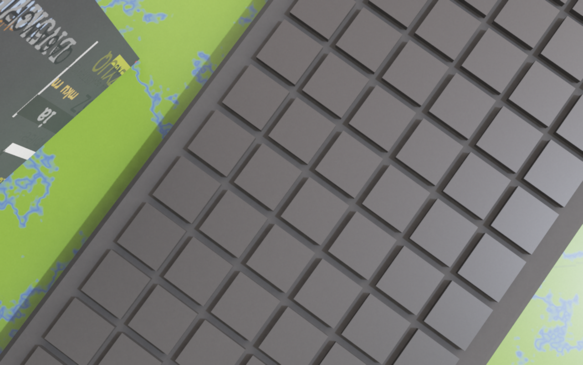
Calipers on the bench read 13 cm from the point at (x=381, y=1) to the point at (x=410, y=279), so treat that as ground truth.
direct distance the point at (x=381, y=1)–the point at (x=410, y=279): 13 cm
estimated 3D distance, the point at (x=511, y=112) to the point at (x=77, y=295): 21.6 cm
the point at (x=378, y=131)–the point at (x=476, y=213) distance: 5.8 cm
